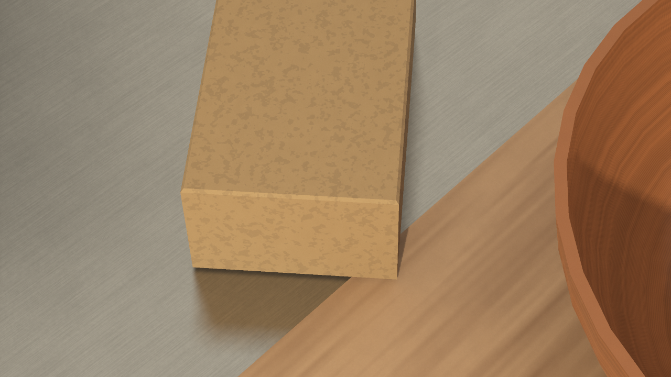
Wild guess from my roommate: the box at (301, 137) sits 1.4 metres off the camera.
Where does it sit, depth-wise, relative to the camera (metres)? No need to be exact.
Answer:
0.4
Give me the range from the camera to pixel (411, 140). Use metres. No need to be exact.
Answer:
0.44
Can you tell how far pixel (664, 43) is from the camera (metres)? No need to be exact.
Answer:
0.4
